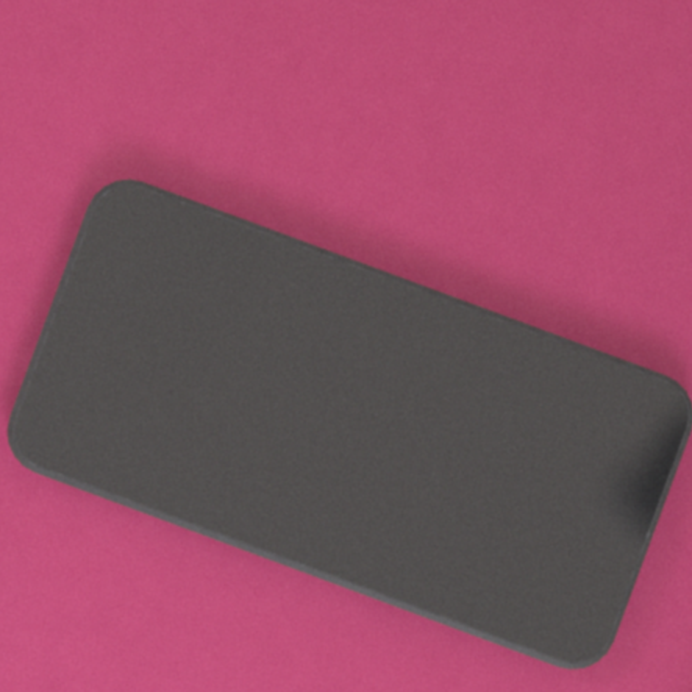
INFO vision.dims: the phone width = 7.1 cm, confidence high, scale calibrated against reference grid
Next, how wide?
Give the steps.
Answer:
Physical size = 7.1 cm (given)
So the width is 7.1 cm.
